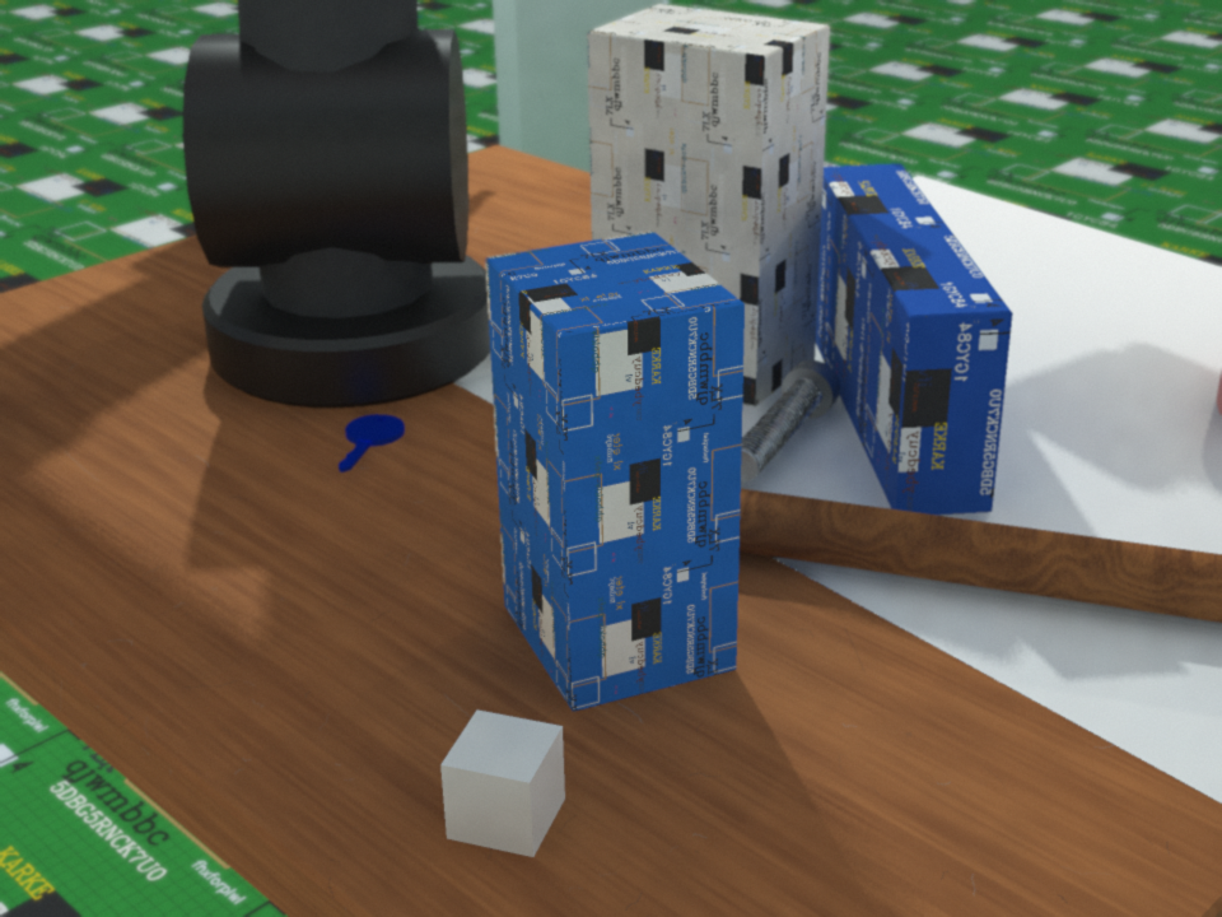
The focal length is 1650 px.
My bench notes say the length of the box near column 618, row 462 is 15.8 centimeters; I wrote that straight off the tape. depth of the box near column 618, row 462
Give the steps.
Real size = 15.8 cm (given)
Opposite edges: (612, 237), (637, 694)
Size in the image = √((637 - 612)² + (694 - 237)²) = 458 px
Depth = focal length × real size / size in the image = 1650 × 15.8 / 458 = 56.9 cm
